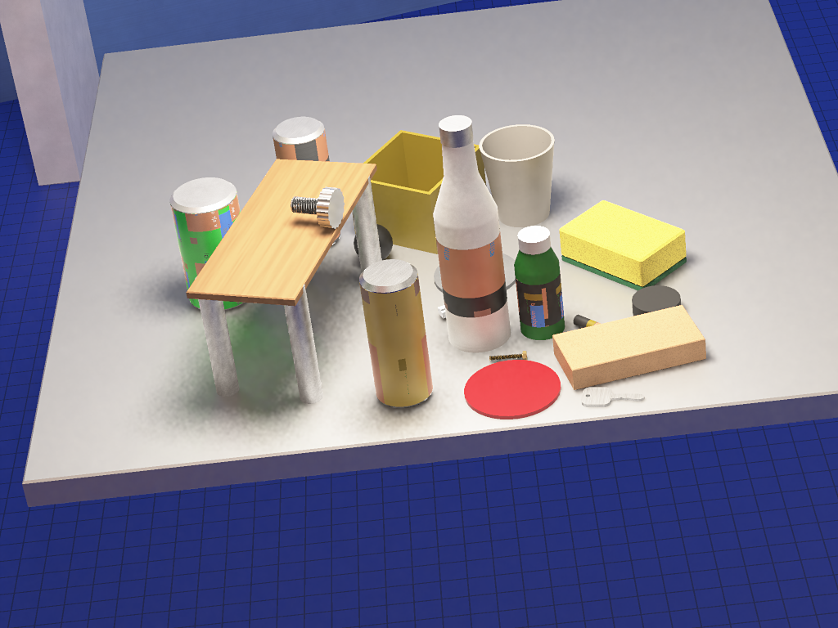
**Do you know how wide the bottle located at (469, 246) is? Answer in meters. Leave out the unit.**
0.06

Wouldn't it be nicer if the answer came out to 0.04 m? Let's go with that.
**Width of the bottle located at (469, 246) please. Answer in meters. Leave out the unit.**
0.06

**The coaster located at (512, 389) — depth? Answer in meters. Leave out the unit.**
2.02

